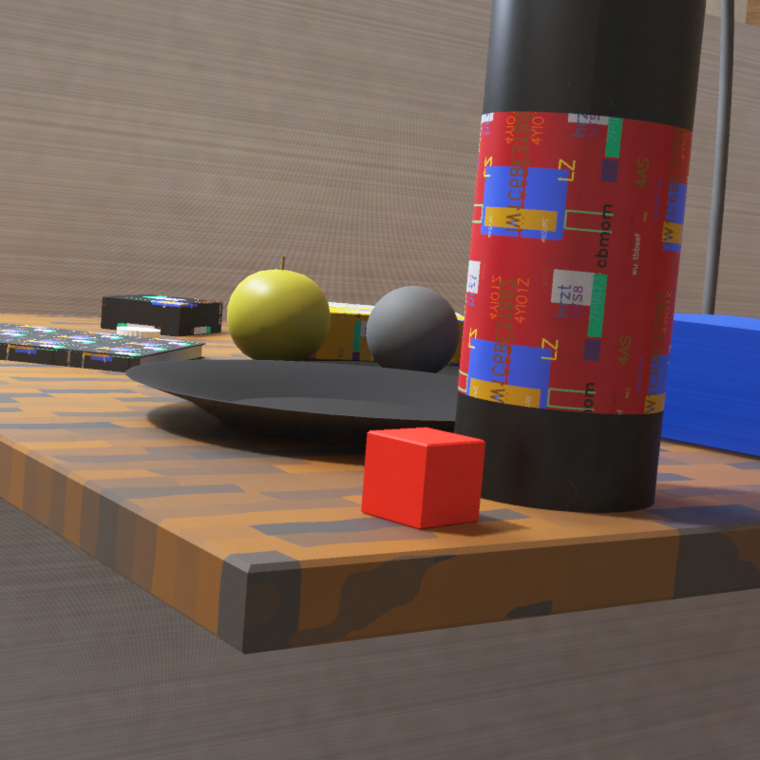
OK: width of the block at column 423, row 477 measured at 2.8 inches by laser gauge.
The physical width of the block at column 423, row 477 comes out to 2.8 inches.
